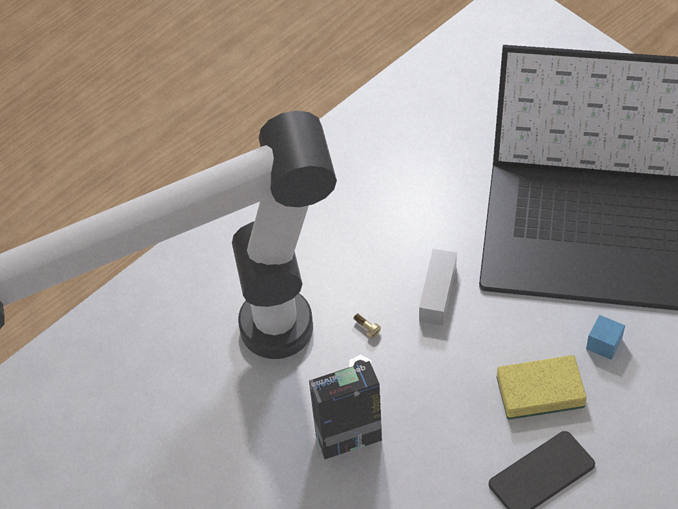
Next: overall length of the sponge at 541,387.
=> Looks like 0.12m.
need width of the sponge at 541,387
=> My estimate is 0.08m.
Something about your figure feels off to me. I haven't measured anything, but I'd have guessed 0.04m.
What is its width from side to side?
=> 0.08m or so.
